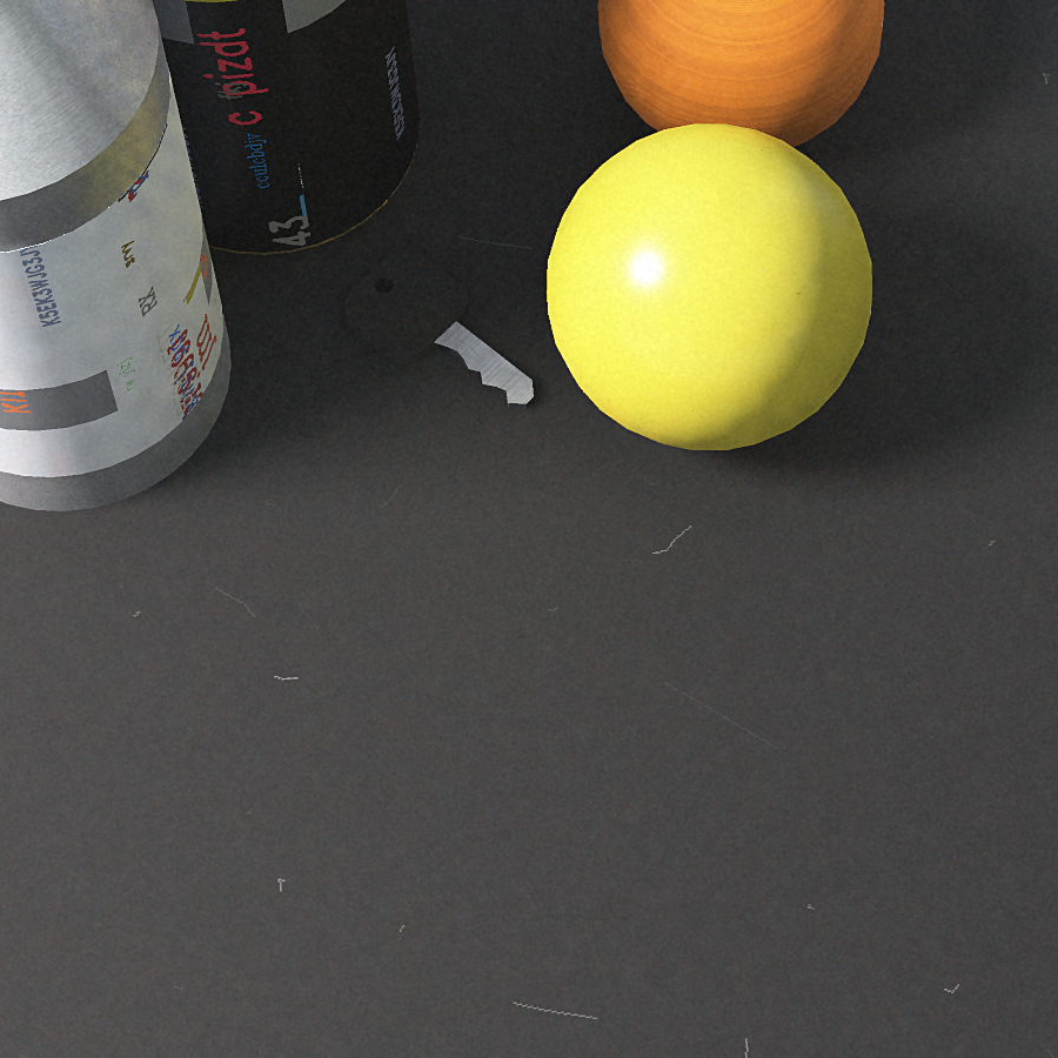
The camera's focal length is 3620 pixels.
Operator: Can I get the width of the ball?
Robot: Roughly 6.5 cm.
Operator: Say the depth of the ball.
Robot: Roughly 70.8 cm.
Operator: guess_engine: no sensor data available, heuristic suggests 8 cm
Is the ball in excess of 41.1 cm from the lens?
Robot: Yes.
